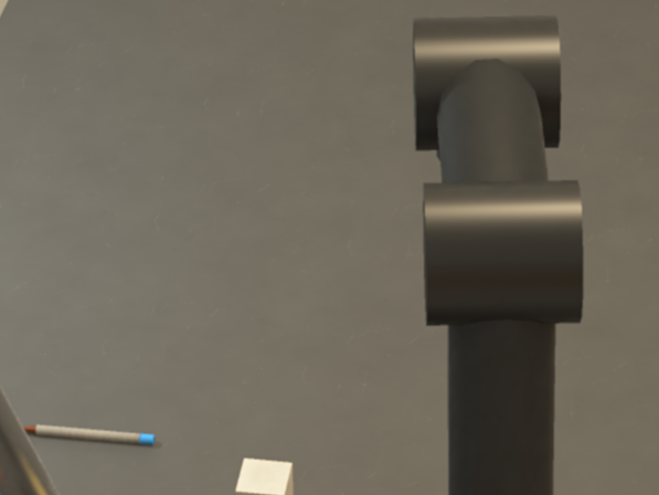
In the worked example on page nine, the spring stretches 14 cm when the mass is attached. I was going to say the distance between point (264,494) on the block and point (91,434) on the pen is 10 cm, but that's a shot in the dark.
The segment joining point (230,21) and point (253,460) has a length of 76 cm.
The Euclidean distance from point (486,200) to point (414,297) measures 92 cm.
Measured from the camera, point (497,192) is 287 cm away.
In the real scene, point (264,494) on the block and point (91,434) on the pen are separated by 21 cm, point to point.
